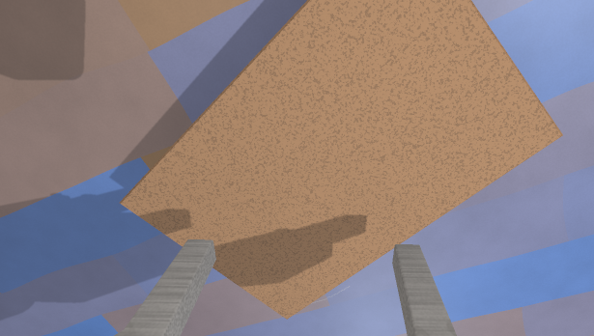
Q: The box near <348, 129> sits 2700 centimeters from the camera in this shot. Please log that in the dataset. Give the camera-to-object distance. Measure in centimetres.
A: I think there's been a mix-up: it looks like 13.6 centimeters, not 2700 centimeters.
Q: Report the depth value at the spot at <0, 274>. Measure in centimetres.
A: 26.7 centimeters.
